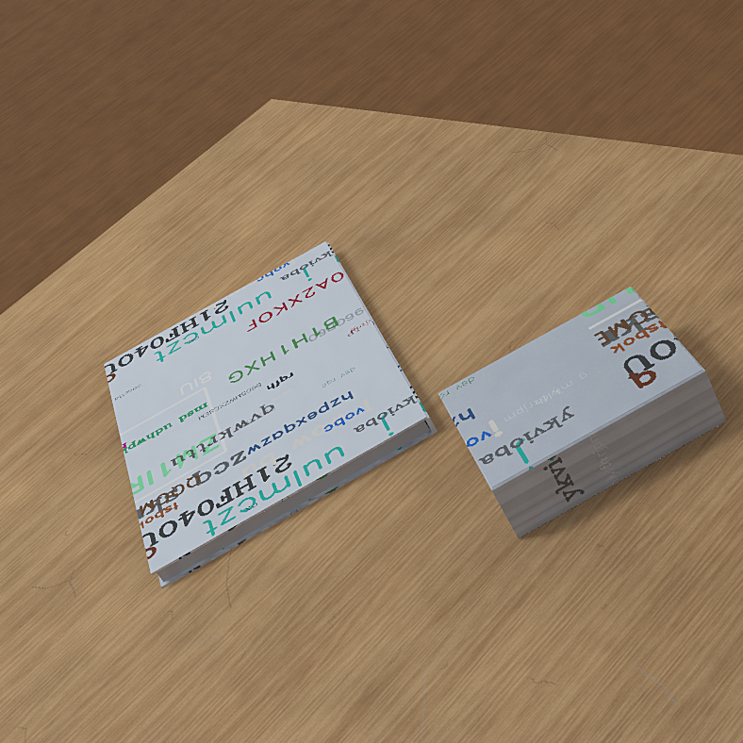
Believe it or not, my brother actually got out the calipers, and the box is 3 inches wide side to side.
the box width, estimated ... 3 inches
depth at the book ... 23 inches
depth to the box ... 19 inches
